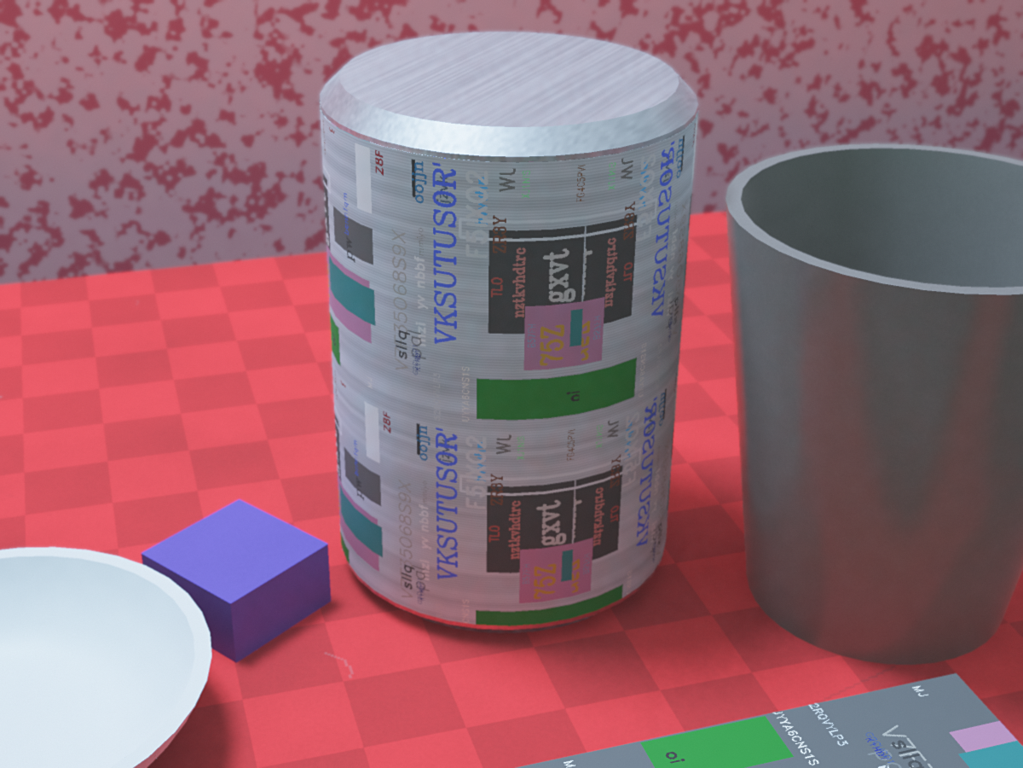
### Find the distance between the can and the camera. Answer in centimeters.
approx. 26.9 centimetres

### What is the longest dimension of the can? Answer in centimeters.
approx. 12.6 centimetres

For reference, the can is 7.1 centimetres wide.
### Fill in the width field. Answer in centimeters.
7.1 centimetres

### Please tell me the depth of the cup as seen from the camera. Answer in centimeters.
approx. 26.5 centimetres

